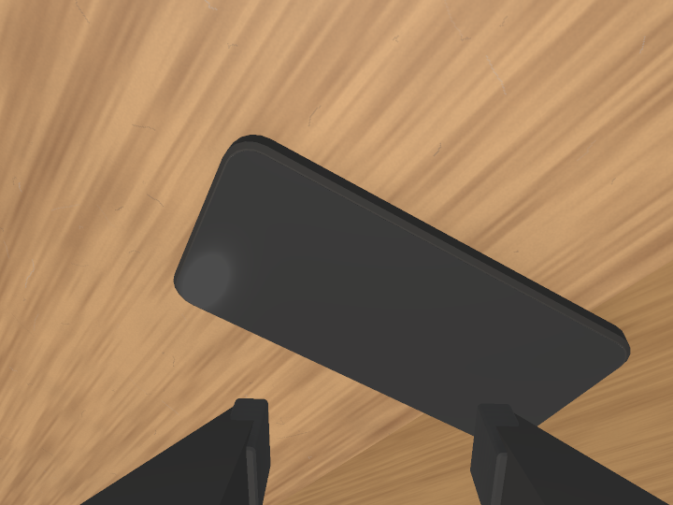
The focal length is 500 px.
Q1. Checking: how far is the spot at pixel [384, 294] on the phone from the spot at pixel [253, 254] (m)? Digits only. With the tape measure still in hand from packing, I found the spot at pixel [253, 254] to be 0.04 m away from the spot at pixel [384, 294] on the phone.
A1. 0.04

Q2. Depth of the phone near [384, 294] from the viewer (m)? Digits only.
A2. 0.15

